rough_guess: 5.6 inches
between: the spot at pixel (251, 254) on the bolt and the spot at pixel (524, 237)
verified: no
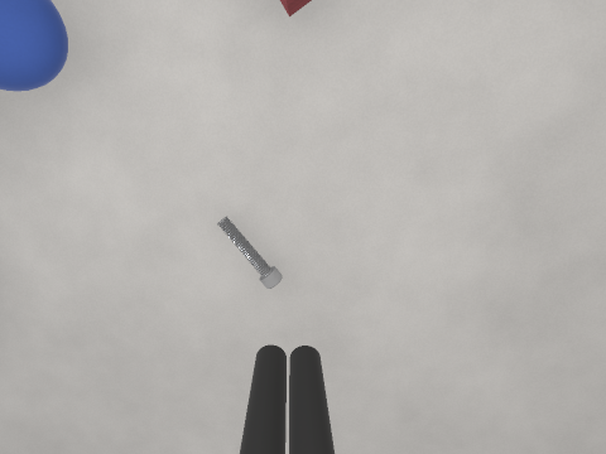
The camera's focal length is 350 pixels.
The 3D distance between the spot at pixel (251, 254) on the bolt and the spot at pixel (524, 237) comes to 4.6 inches.
